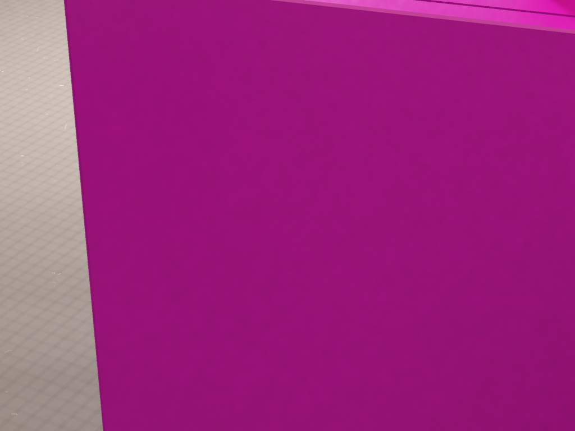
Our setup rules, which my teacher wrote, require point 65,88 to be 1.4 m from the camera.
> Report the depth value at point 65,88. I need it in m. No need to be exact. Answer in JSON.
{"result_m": 1.59}
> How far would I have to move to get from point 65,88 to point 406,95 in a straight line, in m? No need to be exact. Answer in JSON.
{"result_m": 1.21}
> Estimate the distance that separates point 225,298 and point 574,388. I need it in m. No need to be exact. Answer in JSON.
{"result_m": 0.14}
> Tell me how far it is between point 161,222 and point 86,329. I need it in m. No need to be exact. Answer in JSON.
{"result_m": 0.64}
